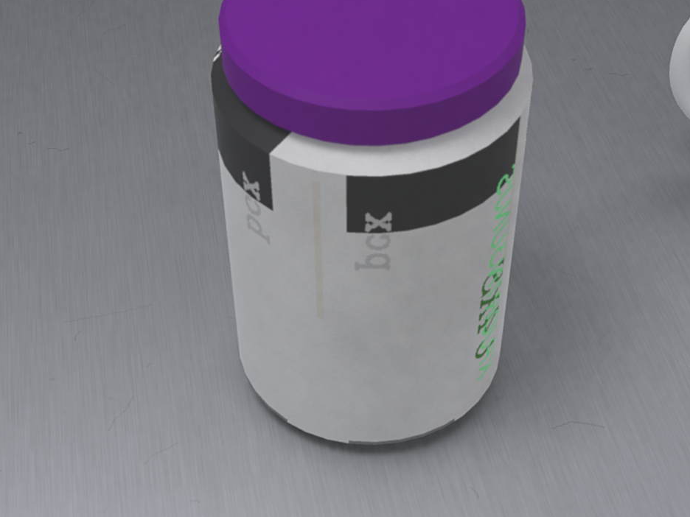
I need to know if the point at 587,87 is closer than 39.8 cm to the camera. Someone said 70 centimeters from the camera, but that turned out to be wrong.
nope
